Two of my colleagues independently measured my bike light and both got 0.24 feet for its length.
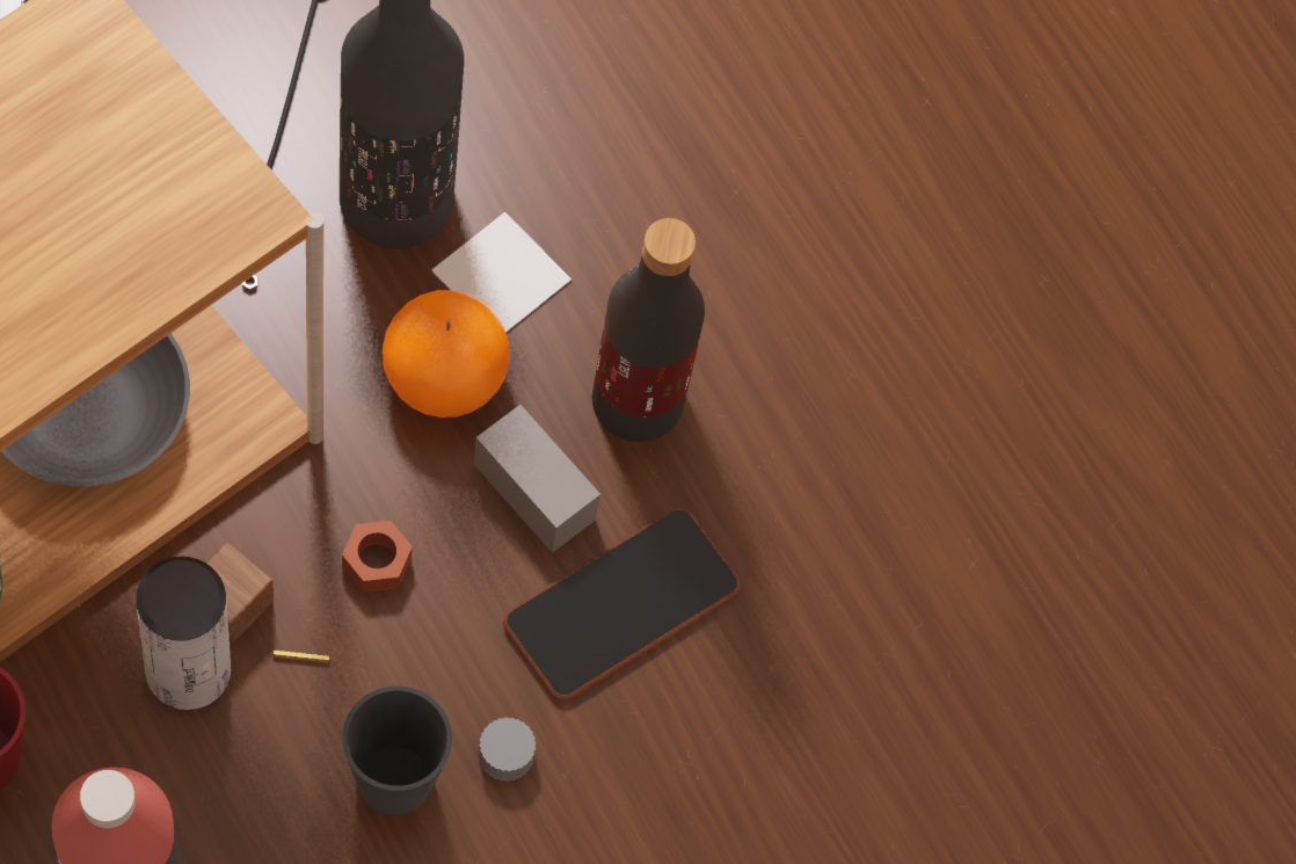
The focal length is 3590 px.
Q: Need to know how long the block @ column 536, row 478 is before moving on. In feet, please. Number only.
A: 0.3
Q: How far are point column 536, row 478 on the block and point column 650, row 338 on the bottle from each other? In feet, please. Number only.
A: 0.4
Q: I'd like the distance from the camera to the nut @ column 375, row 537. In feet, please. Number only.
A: 7.4
